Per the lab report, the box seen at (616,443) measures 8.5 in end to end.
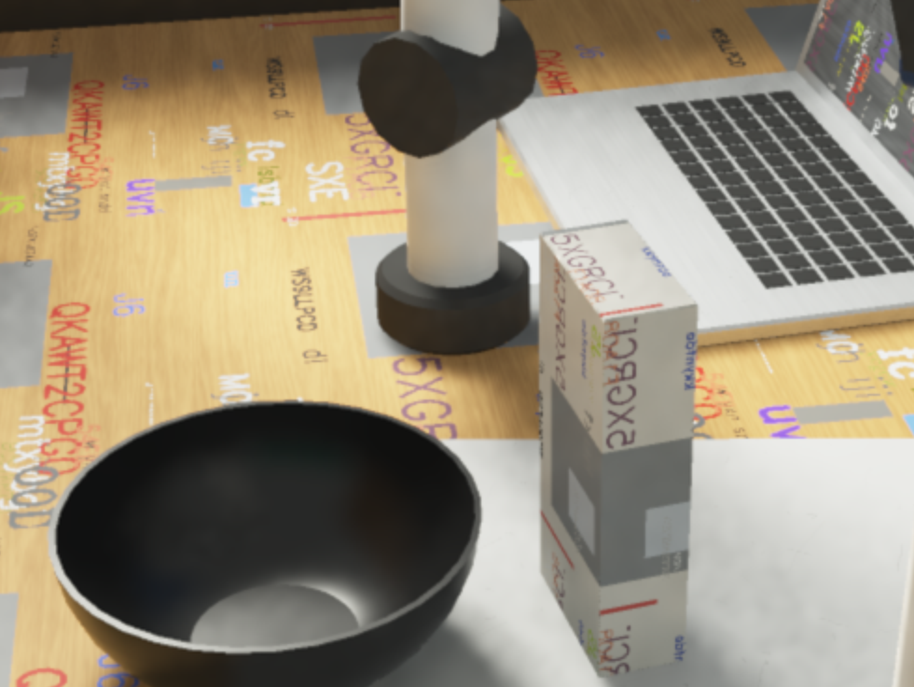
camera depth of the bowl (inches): 42
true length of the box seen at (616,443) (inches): 8.5
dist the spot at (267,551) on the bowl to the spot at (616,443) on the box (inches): 9
